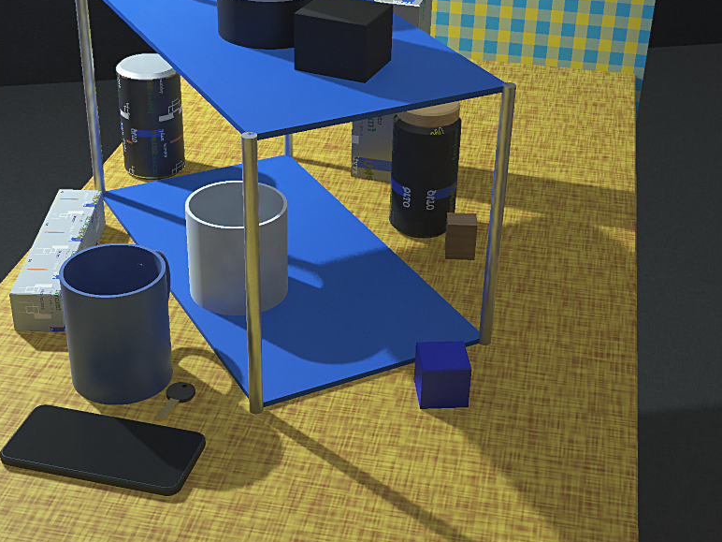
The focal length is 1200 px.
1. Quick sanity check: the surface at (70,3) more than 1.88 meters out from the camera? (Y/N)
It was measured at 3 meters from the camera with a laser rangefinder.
Y
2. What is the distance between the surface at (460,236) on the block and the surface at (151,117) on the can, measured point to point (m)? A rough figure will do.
0.31 meters
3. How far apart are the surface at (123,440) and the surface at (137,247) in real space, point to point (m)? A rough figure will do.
0.14 meters
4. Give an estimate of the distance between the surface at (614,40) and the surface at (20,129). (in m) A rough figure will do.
1.83 meters
